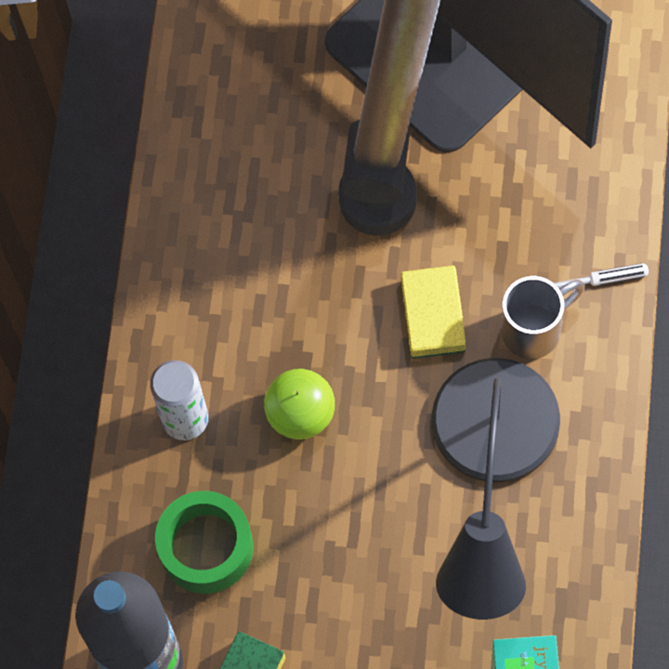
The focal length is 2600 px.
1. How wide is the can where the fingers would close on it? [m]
approx. 0.05 m
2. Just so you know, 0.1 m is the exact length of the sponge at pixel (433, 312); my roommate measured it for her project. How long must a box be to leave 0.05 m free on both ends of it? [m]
0.2 m
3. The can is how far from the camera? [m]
approx. 2.74 m
